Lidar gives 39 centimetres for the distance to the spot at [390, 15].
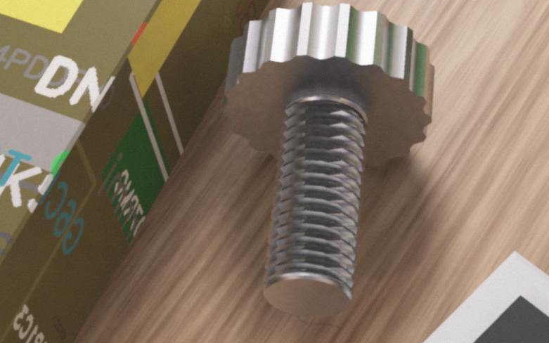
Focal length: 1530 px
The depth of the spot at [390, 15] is 39 centimetres.
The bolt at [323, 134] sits 33.5 centimetres from the camera.
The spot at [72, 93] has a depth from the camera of 32.5 centimetres.
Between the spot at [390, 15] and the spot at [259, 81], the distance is 6.4 centimetres.
